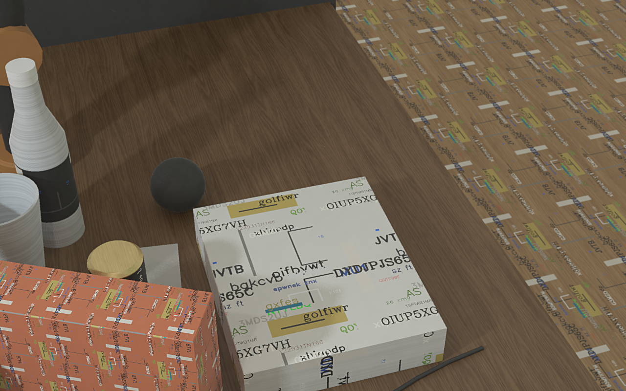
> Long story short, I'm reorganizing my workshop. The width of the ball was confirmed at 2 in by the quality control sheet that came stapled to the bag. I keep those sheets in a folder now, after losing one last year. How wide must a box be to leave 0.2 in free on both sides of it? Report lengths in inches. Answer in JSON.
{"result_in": 2.4}
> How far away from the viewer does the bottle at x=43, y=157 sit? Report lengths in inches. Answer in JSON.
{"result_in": 30.8}
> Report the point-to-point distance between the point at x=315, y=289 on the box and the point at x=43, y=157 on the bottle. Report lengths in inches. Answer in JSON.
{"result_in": 10}
